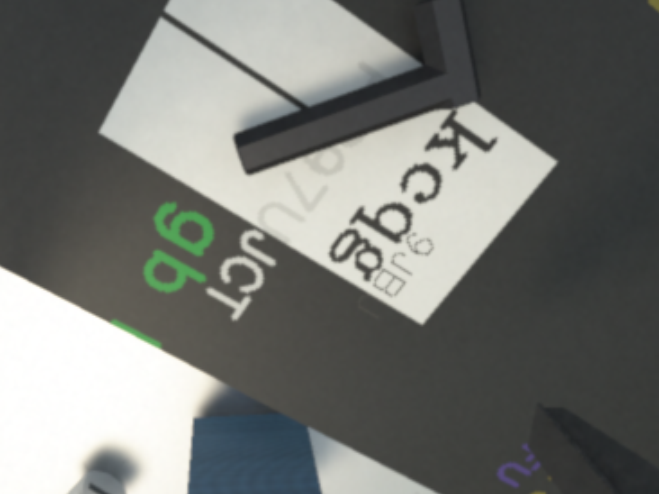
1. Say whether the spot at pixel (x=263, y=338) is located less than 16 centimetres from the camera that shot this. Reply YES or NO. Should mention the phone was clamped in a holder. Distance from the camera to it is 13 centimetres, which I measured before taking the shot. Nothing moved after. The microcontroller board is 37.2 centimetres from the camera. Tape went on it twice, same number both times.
YES
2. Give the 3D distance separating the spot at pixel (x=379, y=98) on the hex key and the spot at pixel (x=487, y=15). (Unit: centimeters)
Straight line: 2.7 centimetres.
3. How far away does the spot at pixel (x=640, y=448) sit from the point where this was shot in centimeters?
The camera is 16 centimetres from the spot at pixel (x=640, y=448).
